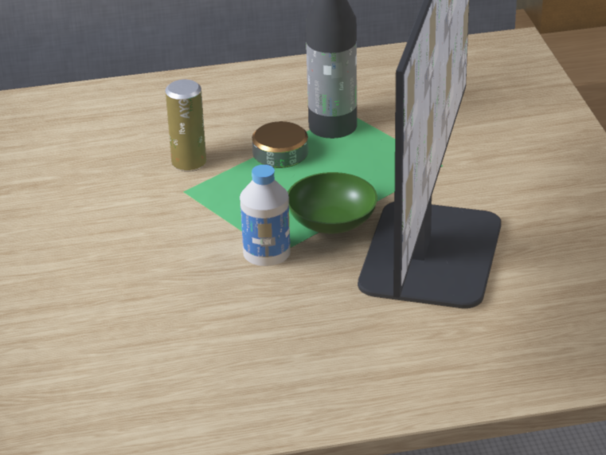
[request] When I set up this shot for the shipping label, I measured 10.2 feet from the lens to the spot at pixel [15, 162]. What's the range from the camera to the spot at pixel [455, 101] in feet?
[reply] 9.4 feet
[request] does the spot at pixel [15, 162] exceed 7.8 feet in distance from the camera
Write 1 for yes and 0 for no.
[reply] 1
